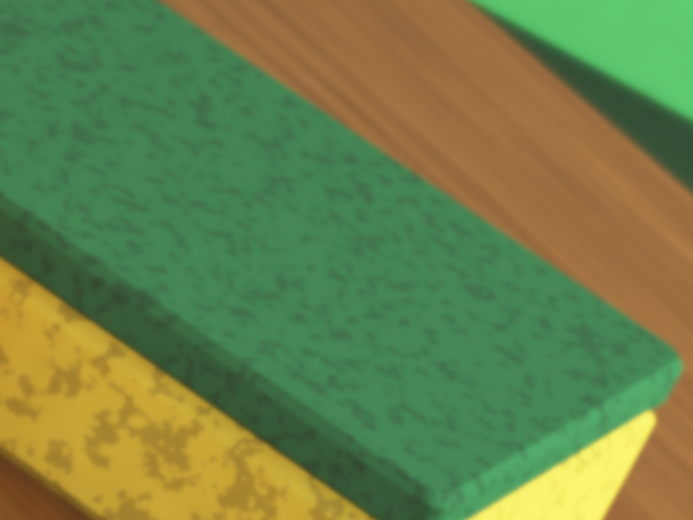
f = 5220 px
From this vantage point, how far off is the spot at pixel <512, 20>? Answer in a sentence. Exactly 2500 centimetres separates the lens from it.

I think there's been a mix-up: it looks like 149.4 centimetres, not 2500 centimetres.

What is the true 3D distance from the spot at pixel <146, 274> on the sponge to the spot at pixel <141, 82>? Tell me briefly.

Straight line: 4.3 centimetres.

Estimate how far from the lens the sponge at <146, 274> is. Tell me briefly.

51.5 centimetres.

